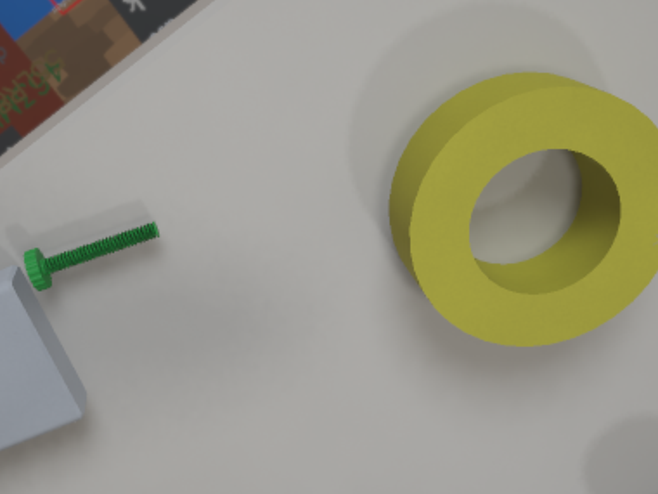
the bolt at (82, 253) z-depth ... 198 millimetres
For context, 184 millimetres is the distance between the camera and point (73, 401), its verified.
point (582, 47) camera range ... 190 millimetres
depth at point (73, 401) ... 184 millimetres
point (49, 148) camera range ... 178 millimetres
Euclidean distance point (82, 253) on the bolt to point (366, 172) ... 60 millimetres
